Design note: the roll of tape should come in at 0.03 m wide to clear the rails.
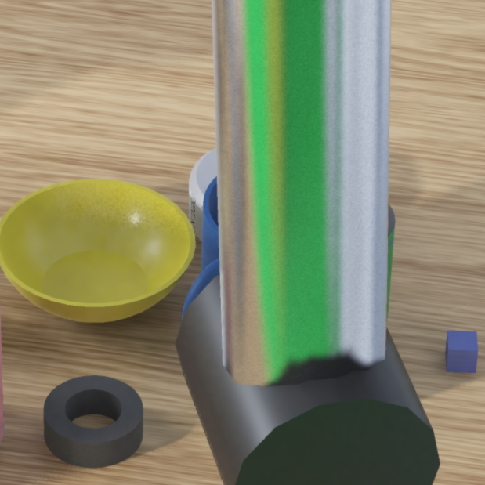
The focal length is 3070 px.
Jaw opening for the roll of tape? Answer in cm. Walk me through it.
Depth ≈ 169.9 cm
Edge pixels: (44, 421), (142, 421)
Size in the image = 142 - 44 = 98 px
Physical size = depth * size in the image / focal length = 169.9 * 98 / 3070 = 5.4 cm
